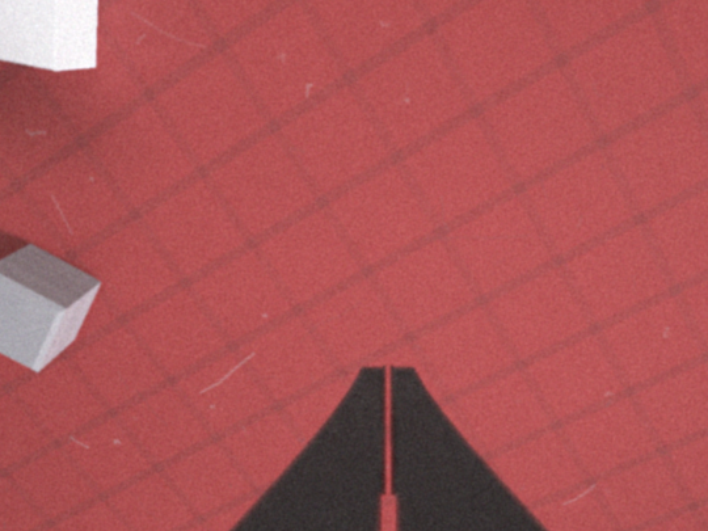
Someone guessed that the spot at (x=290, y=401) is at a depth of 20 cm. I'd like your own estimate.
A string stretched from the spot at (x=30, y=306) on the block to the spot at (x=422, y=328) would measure 10.9 cm.
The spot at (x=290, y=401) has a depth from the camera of 20.1 cm.
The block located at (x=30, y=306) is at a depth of 17.1 cm.
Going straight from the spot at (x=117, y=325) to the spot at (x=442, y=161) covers 11.2 cm.
